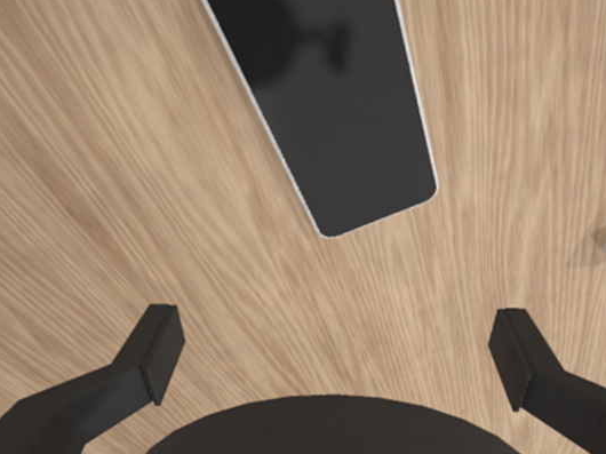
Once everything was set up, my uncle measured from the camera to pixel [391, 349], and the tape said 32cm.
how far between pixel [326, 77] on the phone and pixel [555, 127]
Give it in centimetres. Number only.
12.6
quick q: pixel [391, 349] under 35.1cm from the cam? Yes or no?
yes
